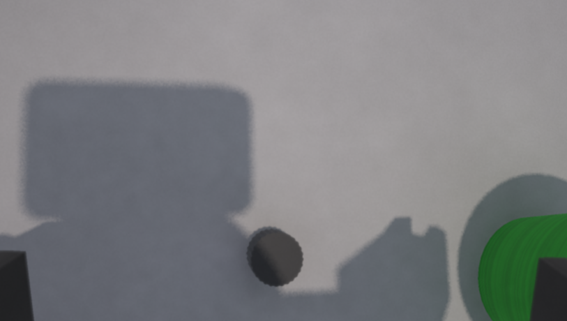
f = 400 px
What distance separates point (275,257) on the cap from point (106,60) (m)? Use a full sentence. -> The vector from point (275,257) on the cap to point (106,60) has a length of 0.086 m.
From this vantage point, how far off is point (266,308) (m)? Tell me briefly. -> The camera sees point (266,308) at a depth of 0.137 m.
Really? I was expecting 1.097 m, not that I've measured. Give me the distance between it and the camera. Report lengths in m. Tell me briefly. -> Measured from the camera, point (266,308) is 0.137 m away.
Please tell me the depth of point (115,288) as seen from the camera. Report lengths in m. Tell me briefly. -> The range from the camera to point (115,288) is 0.128 m.
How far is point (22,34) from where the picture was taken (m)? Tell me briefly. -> In camera coordinates, point (22,34) has a depth of 0.129 m.
